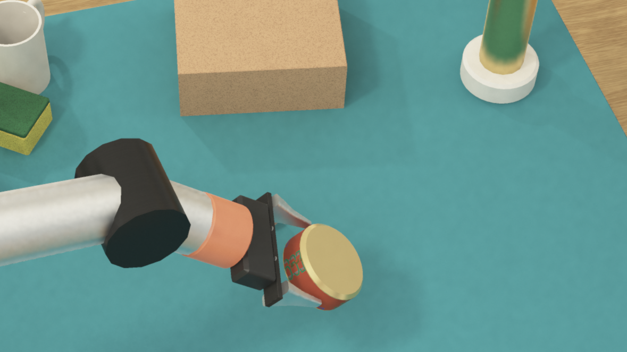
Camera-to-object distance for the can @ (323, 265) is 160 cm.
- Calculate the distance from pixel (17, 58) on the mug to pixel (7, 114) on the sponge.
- It comes to 8 cm.
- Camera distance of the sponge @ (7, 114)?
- It's 188 cm away.
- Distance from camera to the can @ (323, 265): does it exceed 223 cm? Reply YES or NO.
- NO
